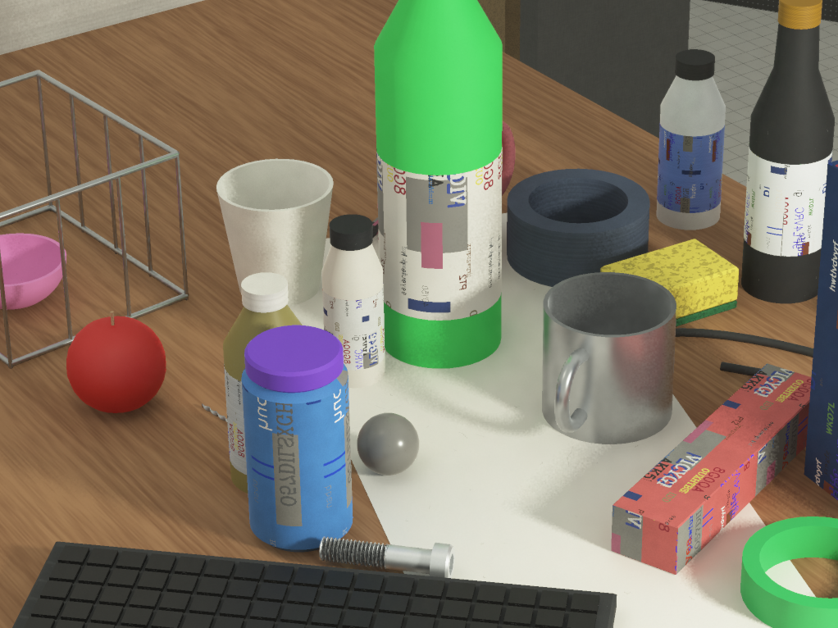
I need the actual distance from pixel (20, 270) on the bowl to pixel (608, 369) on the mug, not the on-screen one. 0.5 m
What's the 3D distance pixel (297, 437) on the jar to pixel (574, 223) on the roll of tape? 0.41 m
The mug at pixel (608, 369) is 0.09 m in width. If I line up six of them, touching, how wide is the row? 0.54 m
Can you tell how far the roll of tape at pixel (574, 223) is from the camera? 1.91 m
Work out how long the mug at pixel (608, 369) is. 0.13 m
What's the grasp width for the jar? 0.07 m
